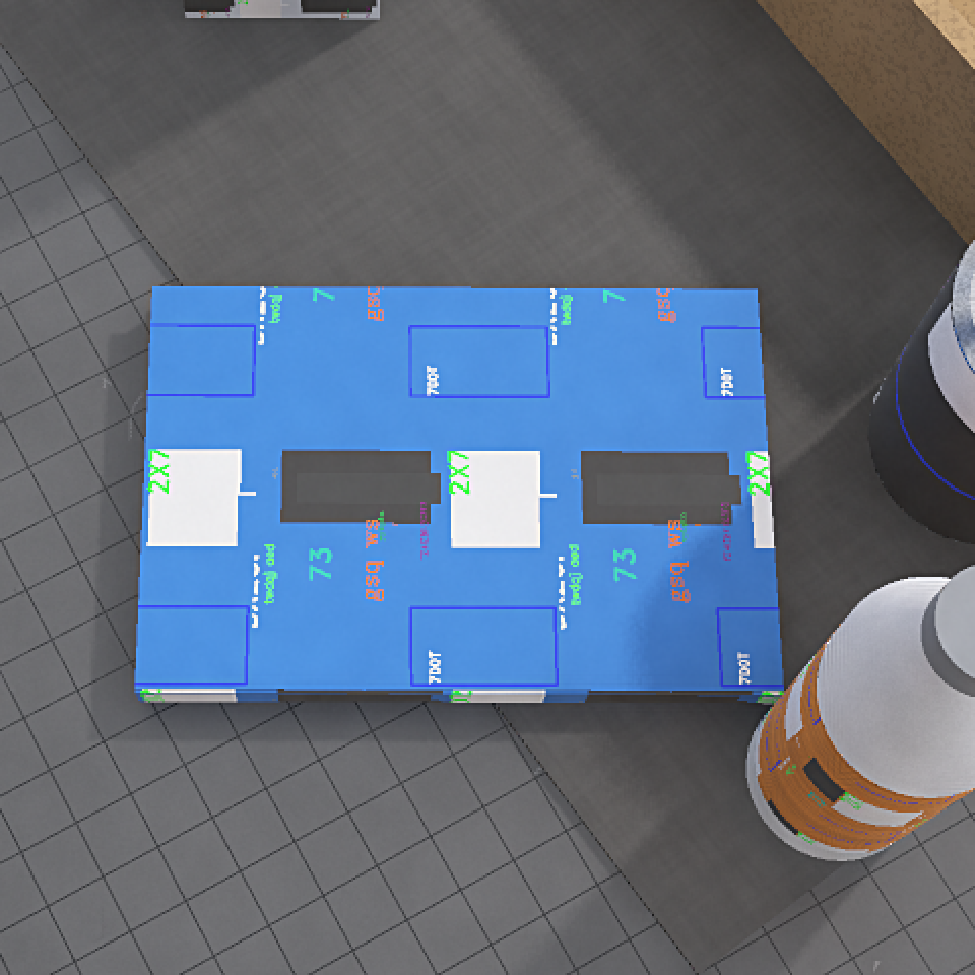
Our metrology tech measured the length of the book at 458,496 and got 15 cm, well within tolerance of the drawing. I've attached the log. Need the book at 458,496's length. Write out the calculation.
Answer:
Real span ≈ 15.0 cm (as stated)
There's nothing to calculate: the length is 15.0 cm.
